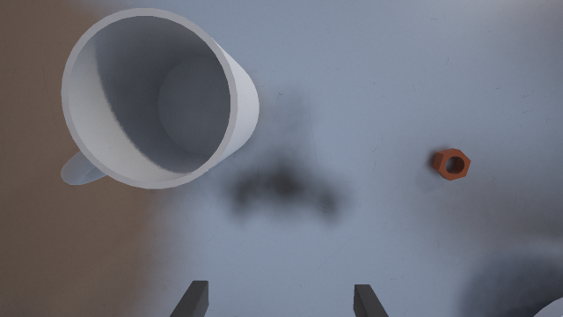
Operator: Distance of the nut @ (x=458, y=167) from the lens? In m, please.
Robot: Roughly 0.214 meters
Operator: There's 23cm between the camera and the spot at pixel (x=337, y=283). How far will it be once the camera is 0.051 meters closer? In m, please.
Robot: 0.179 meters
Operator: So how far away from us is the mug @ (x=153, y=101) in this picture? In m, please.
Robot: Roughly 0.202 meters
